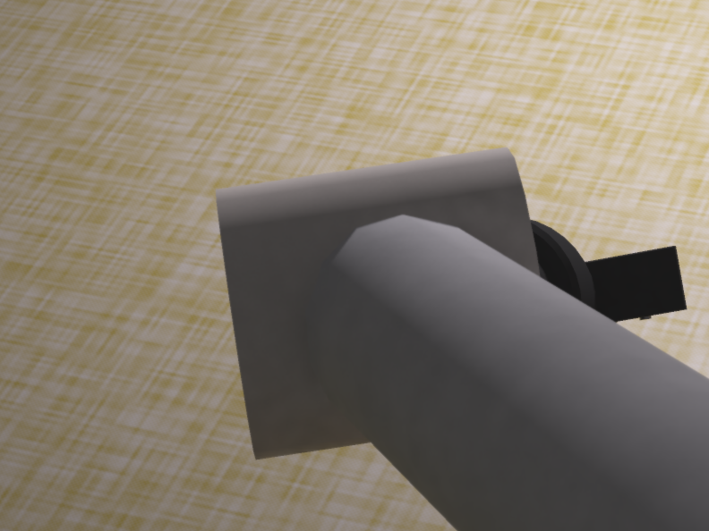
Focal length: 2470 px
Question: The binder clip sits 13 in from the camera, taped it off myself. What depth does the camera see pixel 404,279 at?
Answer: ~25.1 in

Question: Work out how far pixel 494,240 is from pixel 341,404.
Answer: ~2.6 in

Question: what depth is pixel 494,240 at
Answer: ~27.4 in

